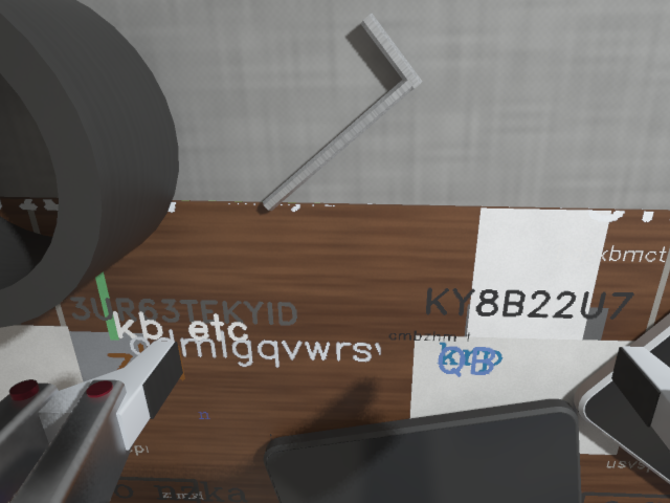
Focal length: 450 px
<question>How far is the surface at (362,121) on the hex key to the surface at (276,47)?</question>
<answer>1.5 inches.</answer>
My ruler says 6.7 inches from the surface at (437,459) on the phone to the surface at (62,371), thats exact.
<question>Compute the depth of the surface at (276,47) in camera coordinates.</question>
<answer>5.9 inches.</answer>
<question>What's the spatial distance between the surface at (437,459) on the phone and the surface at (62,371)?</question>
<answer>6.7 inches.</answer>
